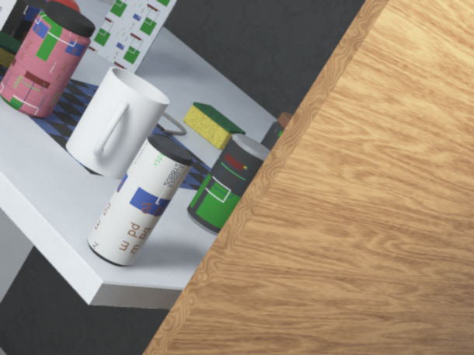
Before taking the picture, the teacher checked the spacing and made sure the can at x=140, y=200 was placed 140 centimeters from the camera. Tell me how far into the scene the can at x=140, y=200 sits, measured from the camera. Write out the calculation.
Depth ≈ 140.0 cm (as stated)
So the depth is 140.0 cm.
